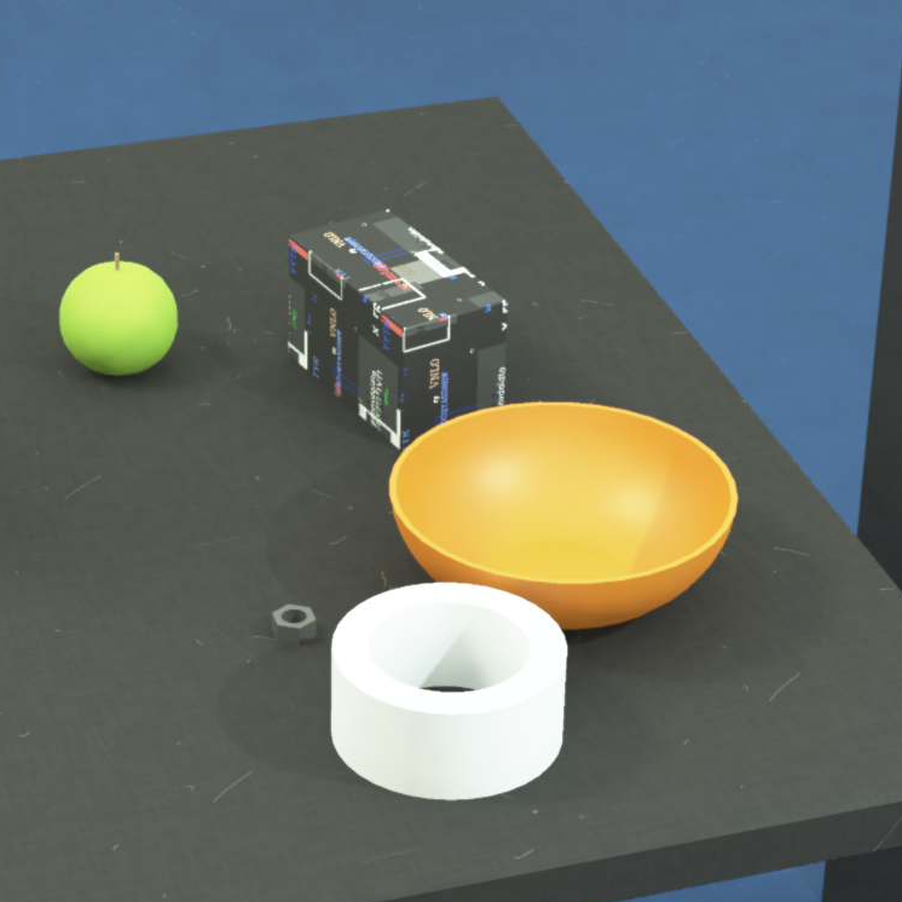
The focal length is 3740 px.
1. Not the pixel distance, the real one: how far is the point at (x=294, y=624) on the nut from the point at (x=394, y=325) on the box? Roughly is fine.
Measured point to point, the point at (x=294, y=624) on the nut and the point at (x=394, y=325) on the box are 0.2 metres apart.
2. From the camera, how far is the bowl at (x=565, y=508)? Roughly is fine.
Seen from the camera, the bowl at (x=565, y=508) lies at a depth of 1.9 metres.
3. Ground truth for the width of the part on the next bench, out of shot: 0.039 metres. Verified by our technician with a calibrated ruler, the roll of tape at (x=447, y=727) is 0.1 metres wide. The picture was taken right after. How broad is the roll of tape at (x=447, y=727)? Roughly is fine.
The width of the roll of tape at (x=447, y=727) is 0.1 metres.
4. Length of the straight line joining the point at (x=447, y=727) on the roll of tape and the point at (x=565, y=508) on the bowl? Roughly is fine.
A string stretched from the point at (x=447, y=727) on the roll of tape to the point at (x=565, y=508) on the bowl would measure 0.2 metres.
